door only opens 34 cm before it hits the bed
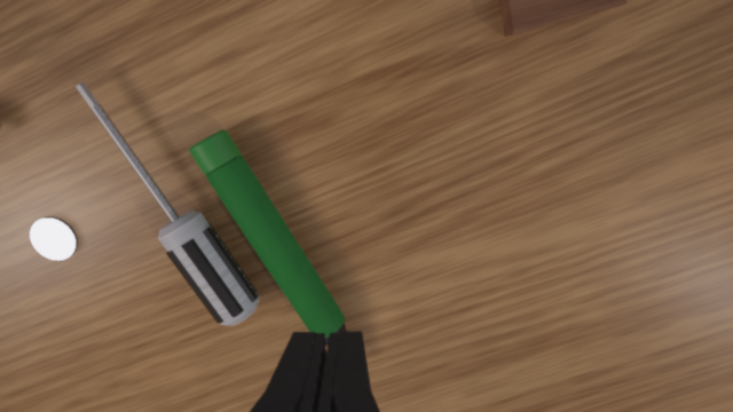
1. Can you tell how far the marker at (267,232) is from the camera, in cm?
Around 19.2 cm
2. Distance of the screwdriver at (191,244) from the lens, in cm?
Around 19 cm
